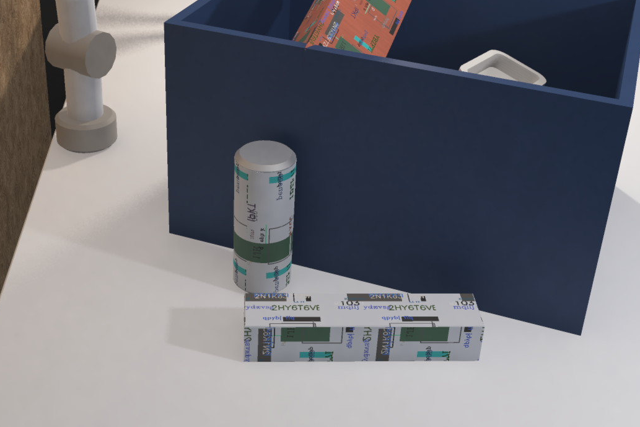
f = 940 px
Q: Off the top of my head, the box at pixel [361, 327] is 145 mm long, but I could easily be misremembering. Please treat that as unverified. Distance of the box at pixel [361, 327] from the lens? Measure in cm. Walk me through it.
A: Actual span ≈ 19.6 cm
Opposite edges: (243, 327), (484, 327)
Apparent span = 484 − 243 = 241 px
Distance from the camera = focal length × actual span / apparent span = 940 × 19.6 / 241 = 76.4 cm
